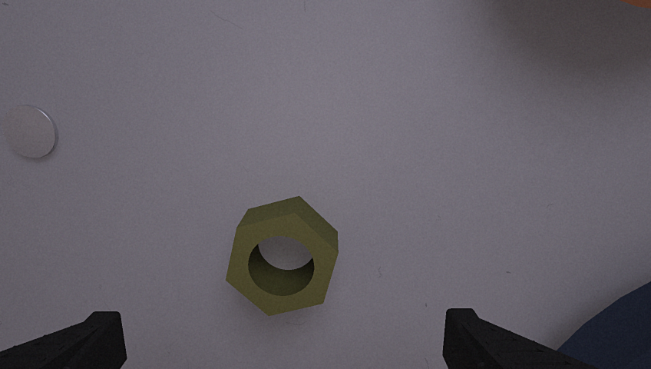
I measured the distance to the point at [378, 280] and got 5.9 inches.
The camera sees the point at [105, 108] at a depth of 5.2 inches.
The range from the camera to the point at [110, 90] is 5.2 inches.
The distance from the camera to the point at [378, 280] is 5.9 inches.
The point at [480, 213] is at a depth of 5.6 inches.
